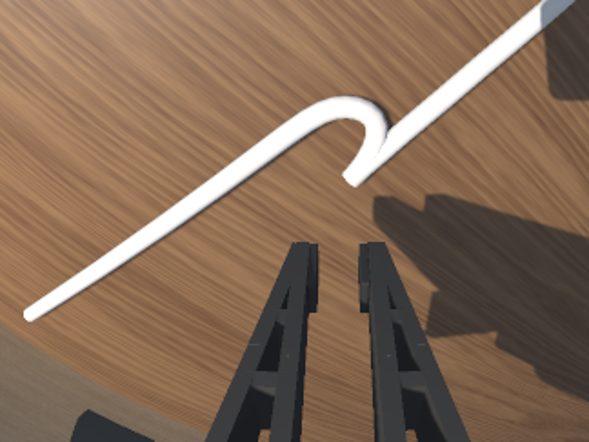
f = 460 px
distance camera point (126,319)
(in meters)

0.2 metres

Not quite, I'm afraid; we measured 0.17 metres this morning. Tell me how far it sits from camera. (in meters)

0.17 metres

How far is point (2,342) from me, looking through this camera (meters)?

1.31 metres

